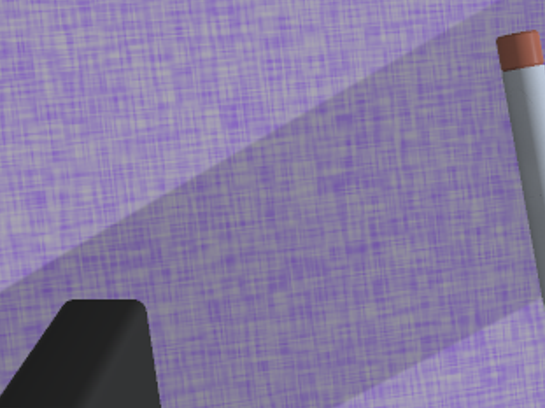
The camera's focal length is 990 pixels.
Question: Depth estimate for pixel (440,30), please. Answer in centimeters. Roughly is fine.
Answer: 37 centimetres

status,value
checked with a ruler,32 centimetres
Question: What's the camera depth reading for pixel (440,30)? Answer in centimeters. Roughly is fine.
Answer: 32 centimetres

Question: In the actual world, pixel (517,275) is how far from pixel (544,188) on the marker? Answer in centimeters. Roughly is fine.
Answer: 3 centimetres

